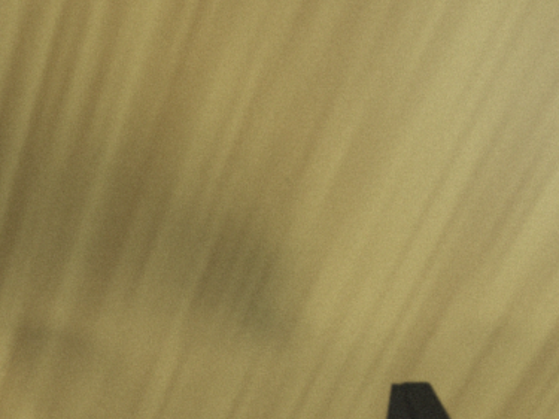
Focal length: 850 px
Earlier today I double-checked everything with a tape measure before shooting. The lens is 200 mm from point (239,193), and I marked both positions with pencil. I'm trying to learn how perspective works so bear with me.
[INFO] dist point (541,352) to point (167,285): 98 mm
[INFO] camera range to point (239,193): 200 mm
